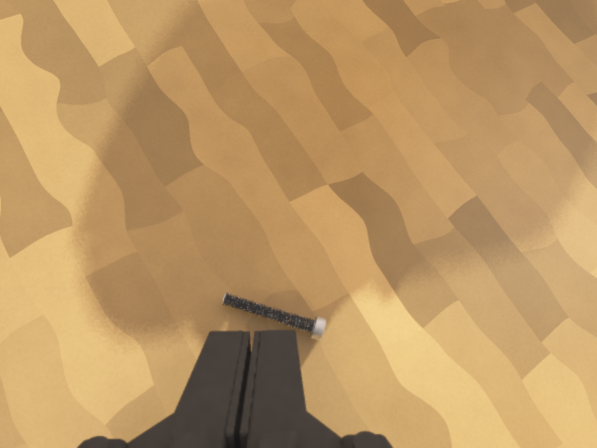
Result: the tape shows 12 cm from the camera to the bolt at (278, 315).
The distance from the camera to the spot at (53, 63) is 14.4 cm.
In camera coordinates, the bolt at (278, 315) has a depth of 12 cm.
